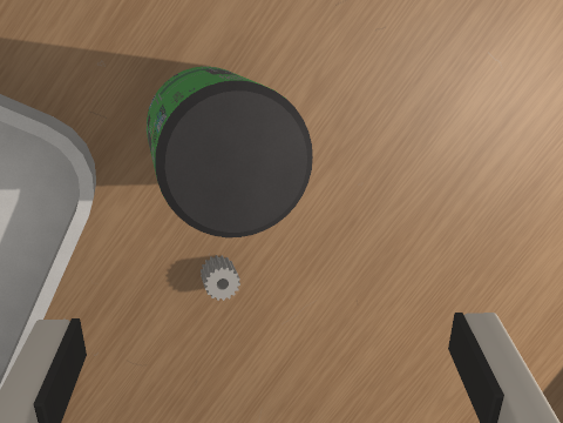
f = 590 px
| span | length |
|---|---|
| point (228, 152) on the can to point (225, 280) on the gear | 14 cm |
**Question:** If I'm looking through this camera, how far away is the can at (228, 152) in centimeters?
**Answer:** 25.5

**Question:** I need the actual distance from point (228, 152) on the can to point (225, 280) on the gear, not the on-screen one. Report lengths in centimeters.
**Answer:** 14

